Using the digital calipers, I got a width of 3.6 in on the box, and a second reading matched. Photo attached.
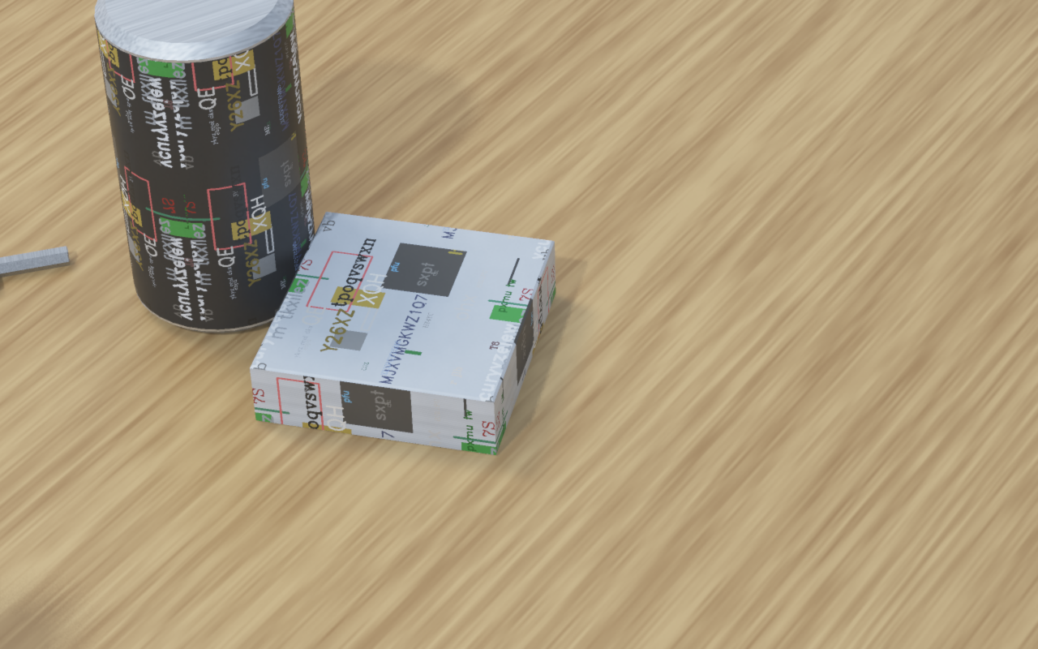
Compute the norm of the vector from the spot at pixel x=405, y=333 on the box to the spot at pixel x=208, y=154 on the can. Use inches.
3.6 in
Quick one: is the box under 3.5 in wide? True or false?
false
